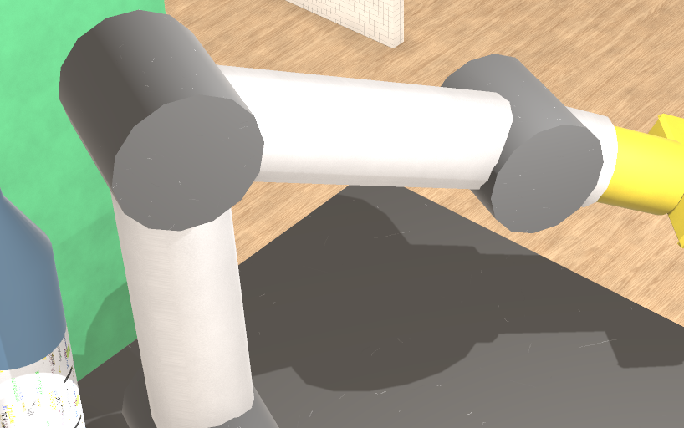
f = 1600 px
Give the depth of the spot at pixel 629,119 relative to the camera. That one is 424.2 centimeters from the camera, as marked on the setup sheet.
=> 424.2 centimeters
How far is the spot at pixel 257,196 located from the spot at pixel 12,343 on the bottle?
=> 233.2 centimeters
